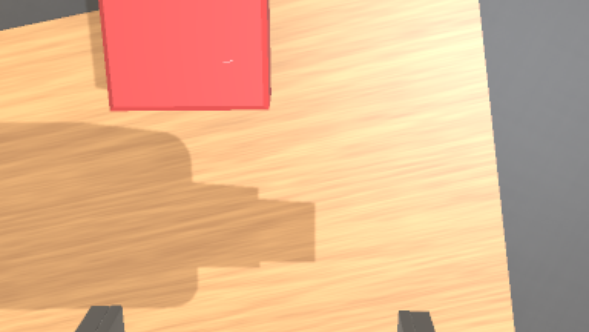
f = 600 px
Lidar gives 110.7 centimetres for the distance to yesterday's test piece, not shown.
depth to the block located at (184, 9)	12.4 centimetres
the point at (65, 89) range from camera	14.9 centimetres
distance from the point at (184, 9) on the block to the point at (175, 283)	7.8 centimetres
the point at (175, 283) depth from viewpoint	16.6 centimetres
